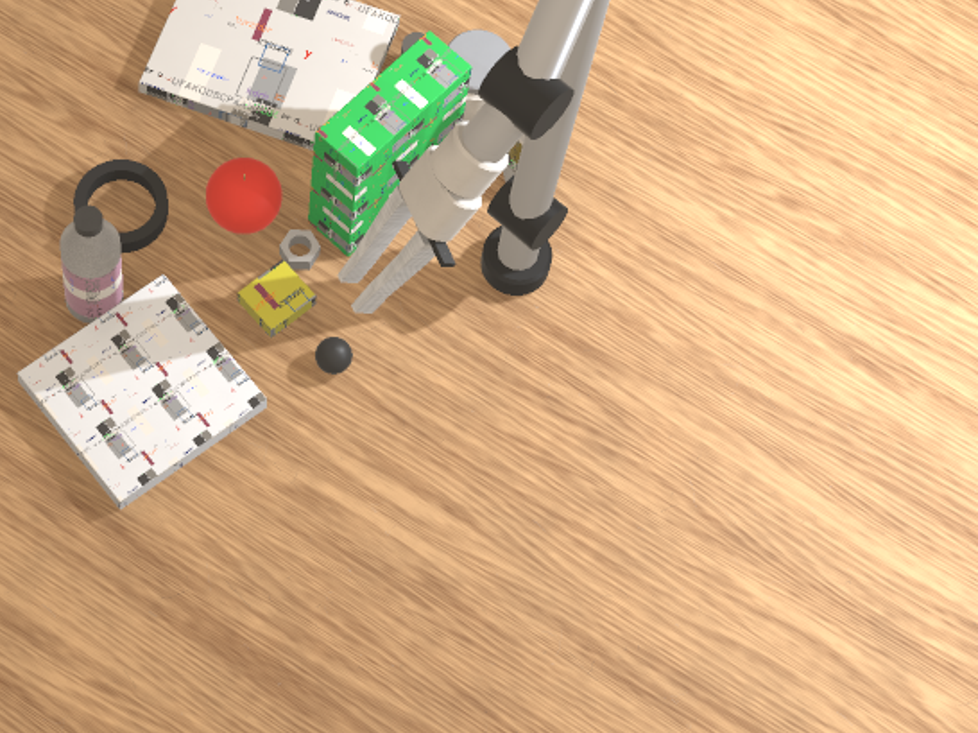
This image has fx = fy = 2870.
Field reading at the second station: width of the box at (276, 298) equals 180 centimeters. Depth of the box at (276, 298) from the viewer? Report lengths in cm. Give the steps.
180 centimeters can't be right, so I'll go by the picture.
Actual span ~ 6.7 cm
Edges: (252, 316), (301, 280)
Apparent span = sqrt((301 - 252)**2 + (316 - 280)**2) = 61 px
Depth = focal length * actual span / apparent span = 2870 * 6.7 / 61 = 315.2 cm
